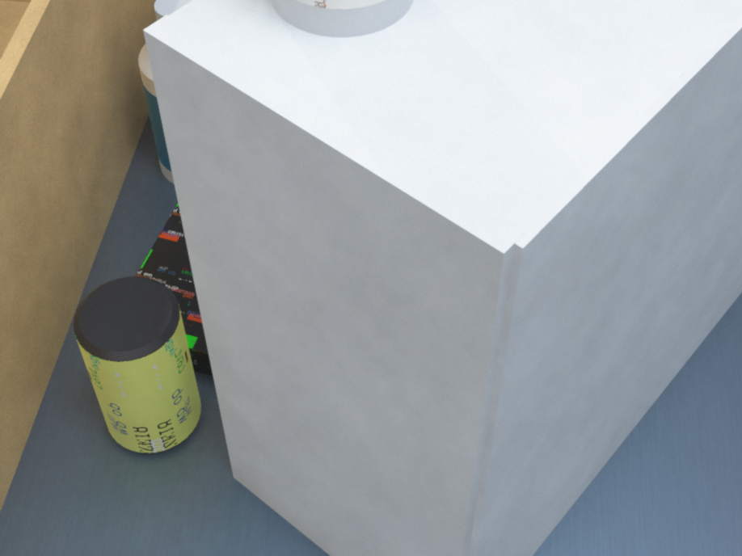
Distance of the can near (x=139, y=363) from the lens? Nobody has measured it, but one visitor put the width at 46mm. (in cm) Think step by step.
Real span ≈ 6.3 cm
Edge pixels: (92, 380), (188, 348)
Span in pixels = √((188 − 92)² + (380 − 348)²) = 101 px
Focal length ≈ 1120 px
Distance = focal length × real span ÷ span in pixels = 1120 × 6.3 ÷ 101 = 69.9 cm
